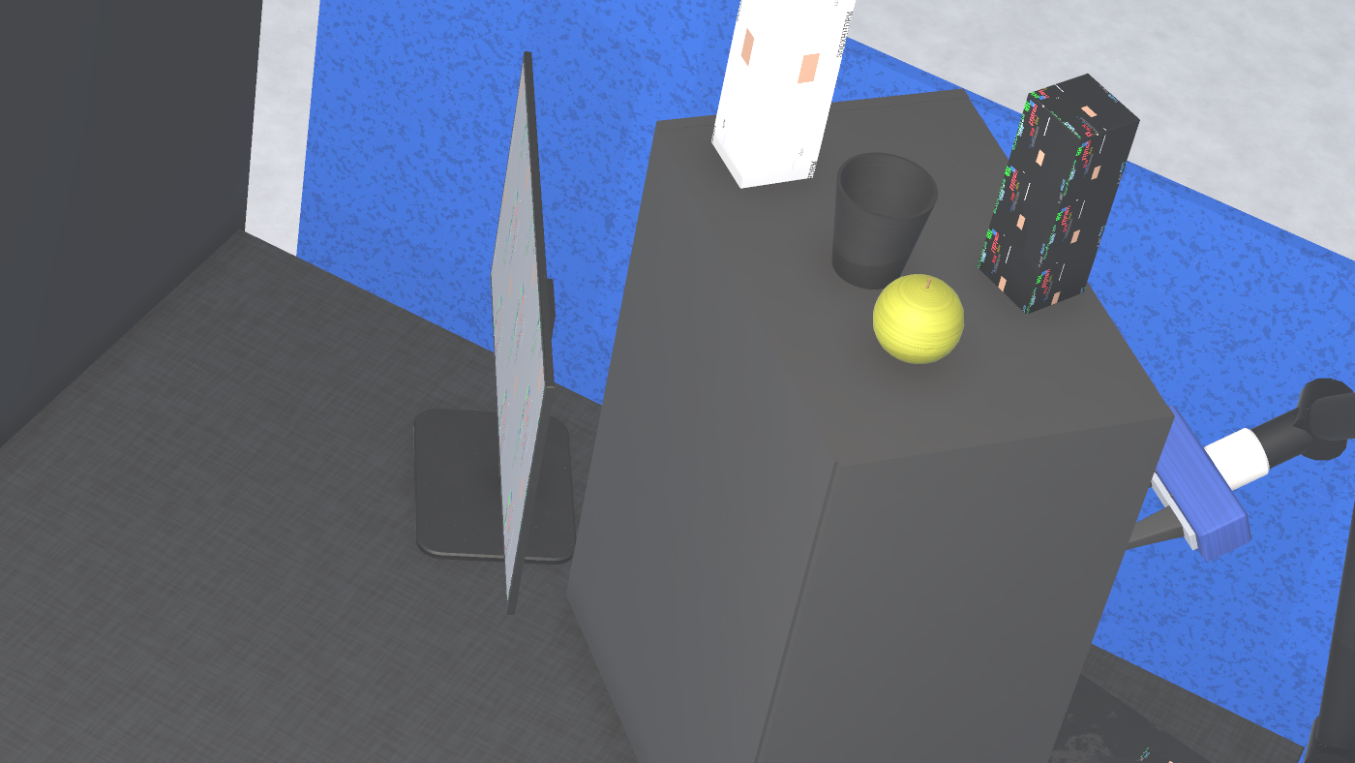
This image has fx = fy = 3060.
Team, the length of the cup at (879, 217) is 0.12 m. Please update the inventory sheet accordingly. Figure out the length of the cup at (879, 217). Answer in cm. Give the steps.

Physical span: about 12.0 cm (your figure)
There's nothing to calculate: the length is 12.0 cm.
